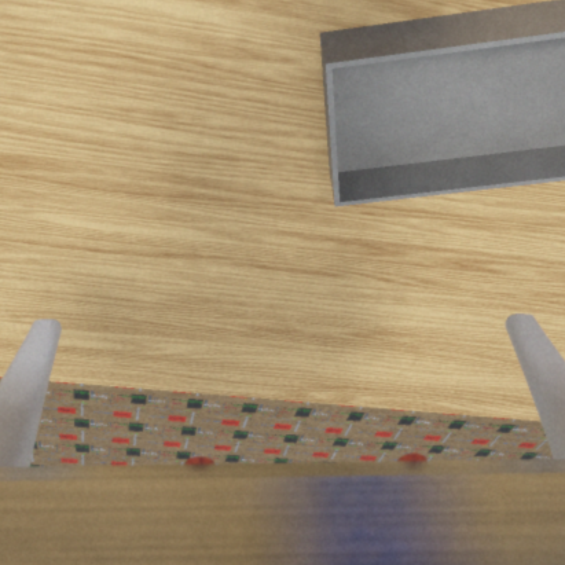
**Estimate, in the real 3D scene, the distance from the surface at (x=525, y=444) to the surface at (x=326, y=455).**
The vector from the surface at (x=525, y=444) to the surface at (x=326, y=455) has a length of 73.7cm.

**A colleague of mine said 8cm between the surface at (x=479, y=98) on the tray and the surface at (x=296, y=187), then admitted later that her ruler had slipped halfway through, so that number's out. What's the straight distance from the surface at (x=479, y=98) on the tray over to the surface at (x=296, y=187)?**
The Euclidean distance from the surface at (x=479, y=98) on the tray to the surface at (x=296, y=187) measures 8.3cm.

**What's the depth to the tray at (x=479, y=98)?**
The tray at (x=479, y=98) sits 25.1cm from the camera.

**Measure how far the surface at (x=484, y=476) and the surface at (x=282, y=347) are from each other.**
Straight-line distance, the surface at (x=484, y=476) to the surface at (x=282, y=347): 27.9cm.

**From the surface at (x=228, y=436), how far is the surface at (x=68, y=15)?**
Going straight from the surface at (x=228, y=436) to the surface at (x=68, y=15) covers 221.1cm.

